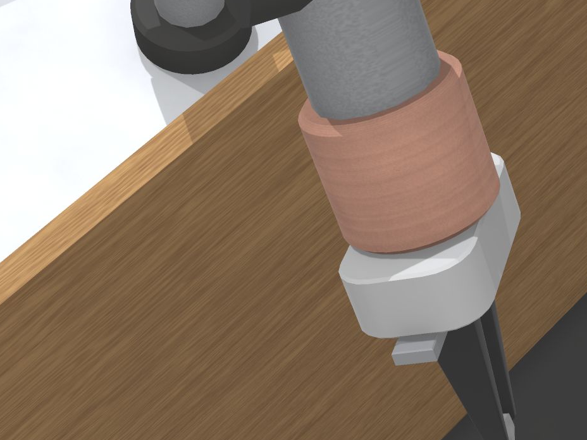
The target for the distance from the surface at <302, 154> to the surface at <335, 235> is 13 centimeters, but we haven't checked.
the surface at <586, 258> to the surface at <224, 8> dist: 96.1 centimeters
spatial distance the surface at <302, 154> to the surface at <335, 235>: 15.7 centimeters
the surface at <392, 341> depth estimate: 140.6 centimeters
